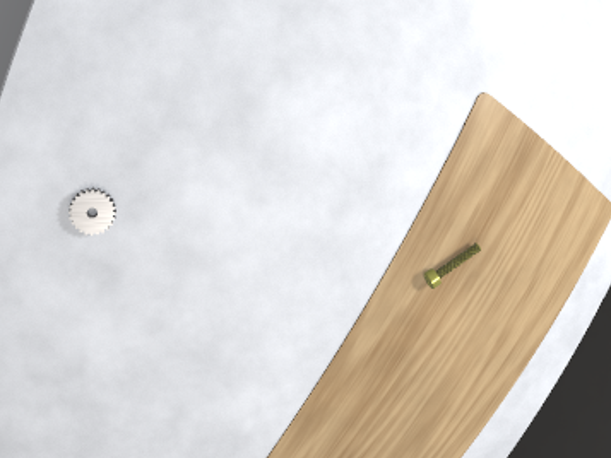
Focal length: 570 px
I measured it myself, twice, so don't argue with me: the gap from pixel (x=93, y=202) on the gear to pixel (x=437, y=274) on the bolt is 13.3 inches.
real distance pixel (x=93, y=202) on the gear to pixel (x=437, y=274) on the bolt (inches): 13.3
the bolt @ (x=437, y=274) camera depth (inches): 22.4
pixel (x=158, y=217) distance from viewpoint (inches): 19.2
